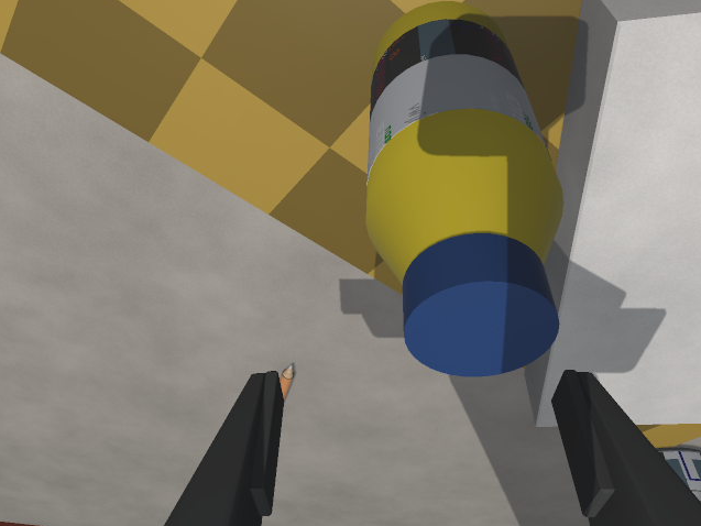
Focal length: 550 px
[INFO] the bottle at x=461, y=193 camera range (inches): 4
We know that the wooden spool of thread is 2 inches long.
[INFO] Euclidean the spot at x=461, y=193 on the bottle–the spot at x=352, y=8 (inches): 4
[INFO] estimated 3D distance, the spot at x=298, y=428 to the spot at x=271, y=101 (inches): 10
